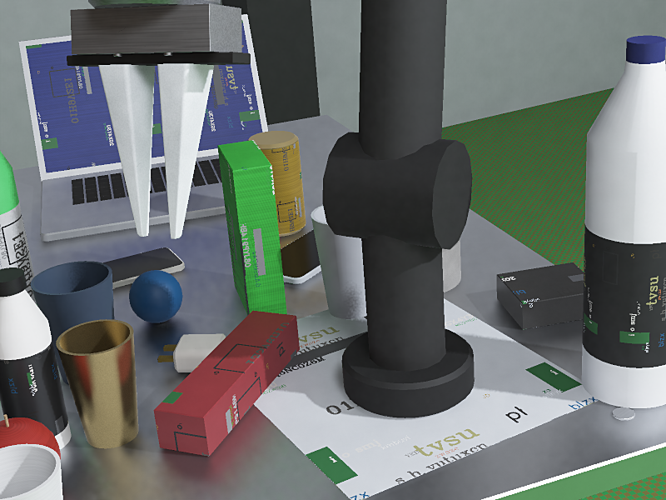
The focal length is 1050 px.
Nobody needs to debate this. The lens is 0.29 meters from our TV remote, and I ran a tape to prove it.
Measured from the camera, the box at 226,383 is 0.924 meters away.
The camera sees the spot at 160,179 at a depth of 1.537 meters.
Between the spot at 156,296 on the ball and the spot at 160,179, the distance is 0.466 meters.
